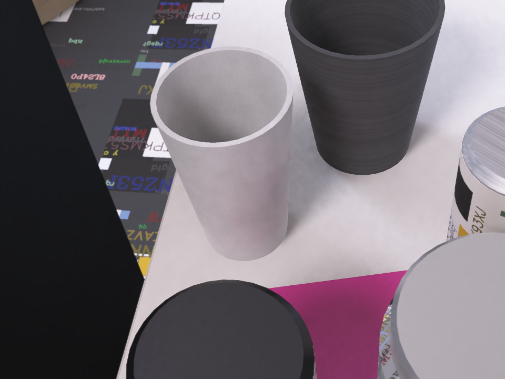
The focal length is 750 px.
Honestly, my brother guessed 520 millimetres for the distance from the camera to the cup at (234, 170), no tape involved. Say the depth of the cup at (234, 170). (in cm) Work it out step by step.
Physical size ≈ 6.5 cm
Endpoints: (167, 150), (289, 155)
Size in pixels = √((289 − 167)² + (155 − 150)²) = 122 px
Distance from the camera = focal length × physical size ÷ size in pixels = 750 × 6.5 ÷ 122 = 40.0 cm
